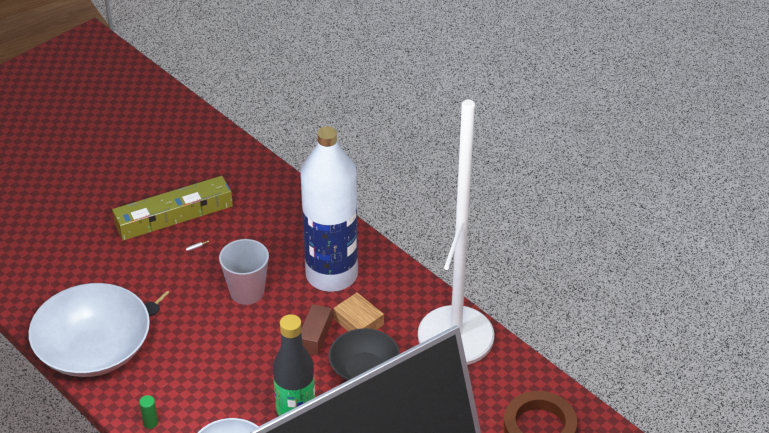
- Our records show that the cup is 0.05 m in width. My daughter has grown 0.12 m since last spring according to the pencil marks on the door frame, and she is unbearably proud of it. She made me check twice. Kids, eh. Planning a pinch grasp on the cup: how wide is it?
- The width of the cup is 0.05 m.
